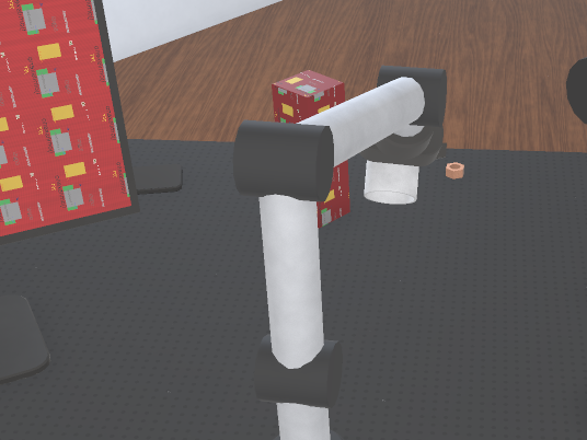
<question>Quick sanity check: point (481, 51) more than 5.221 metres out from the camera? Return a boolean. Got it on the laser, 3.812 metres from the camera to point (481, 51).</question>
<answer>false</answer>
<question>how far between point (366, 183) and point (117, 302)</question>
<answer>0.334 metres</answer>
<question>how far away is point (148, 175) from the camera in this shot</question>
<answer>1.53 metres</answer>
